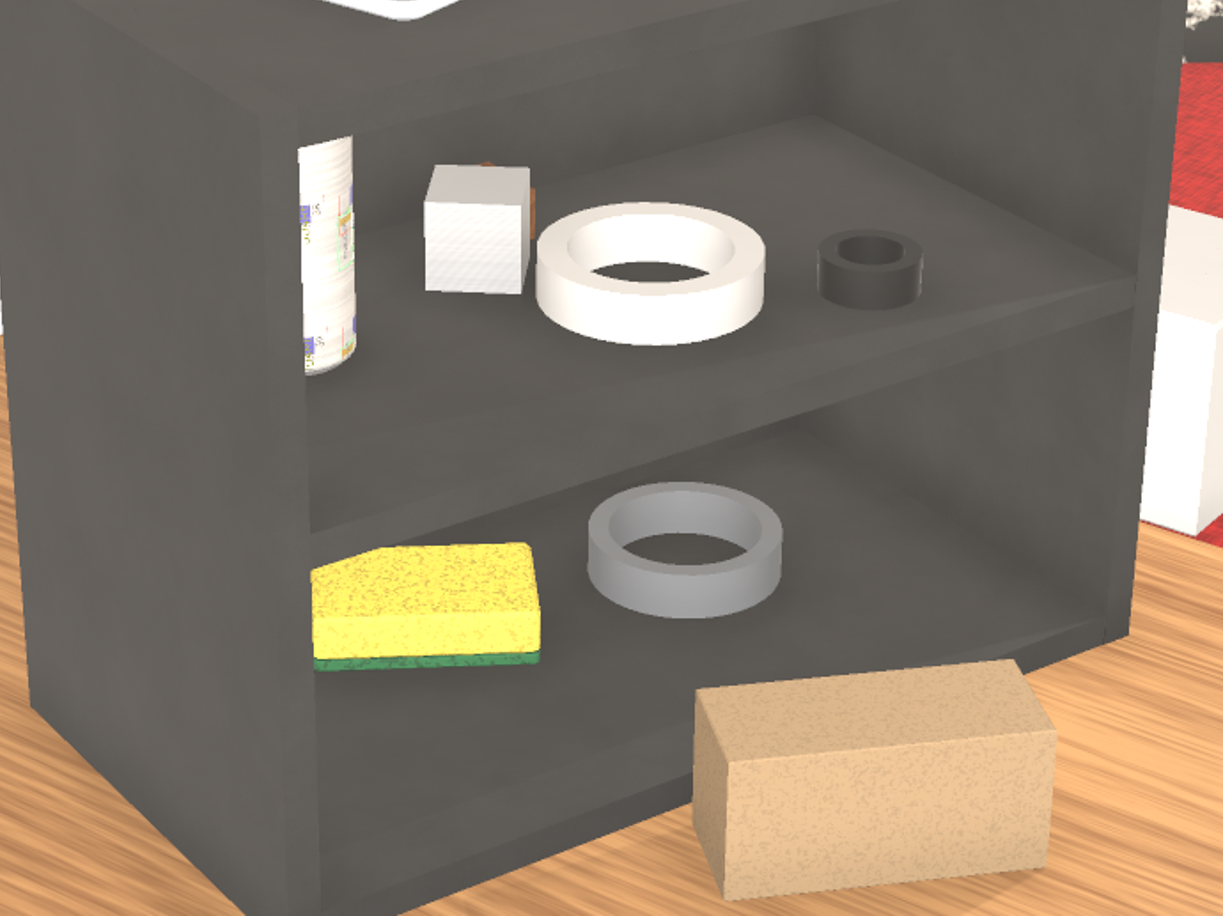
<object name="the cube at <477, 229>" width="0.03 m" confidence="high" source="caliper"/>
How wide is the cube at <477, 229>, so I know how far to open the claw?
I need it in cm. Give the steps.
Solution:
Physical size = 3.0 cm (given)
Answer: 3.0 cm
